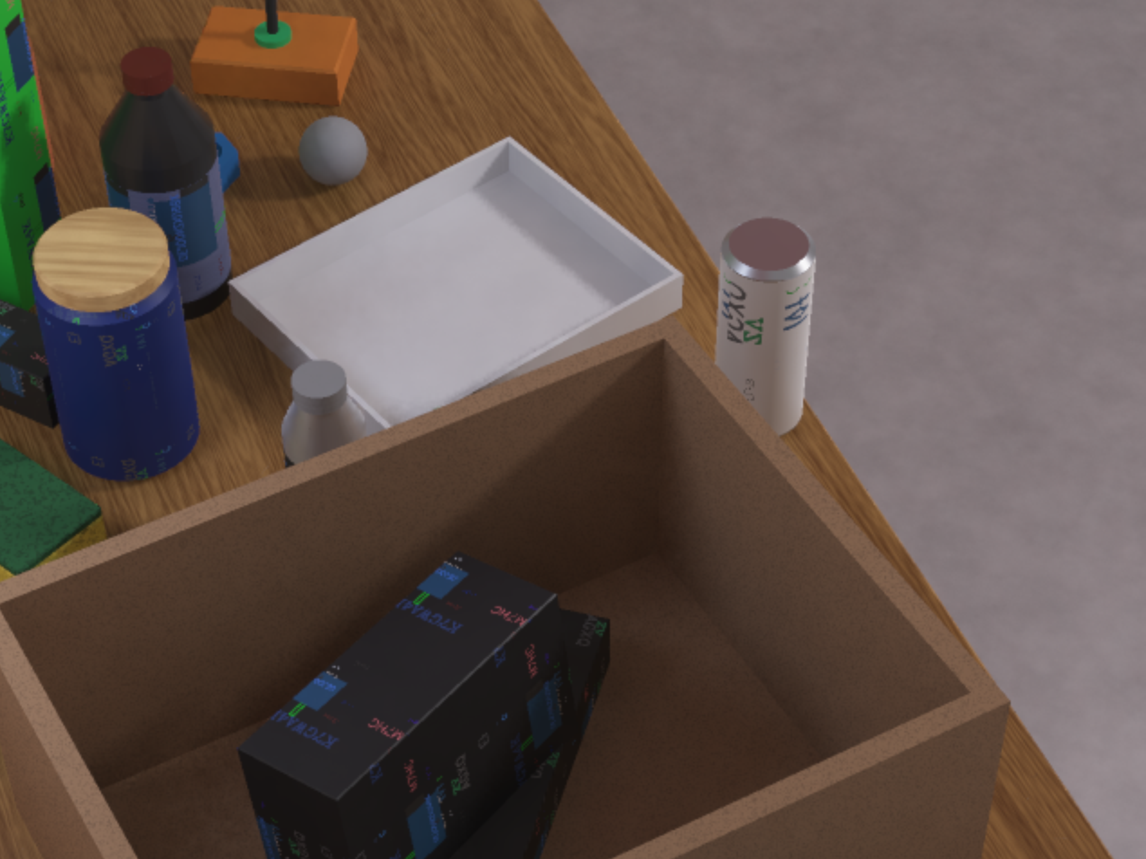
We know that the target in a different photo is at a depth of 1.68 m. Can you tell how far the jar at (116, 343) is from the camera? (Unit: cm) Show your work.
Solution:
Real size ≈ 16.1 cm
Opposite edges: (93, 210), (138, 479)
Size in pixels = sqrt((138 - 93)^2 + (479 - 210)^2) = 273 px
Focal length ≈ 2680 px
Distance from the camera = focal length * real size / size in pixels = 2680 * 16.1 / 273 = 158.1 cm
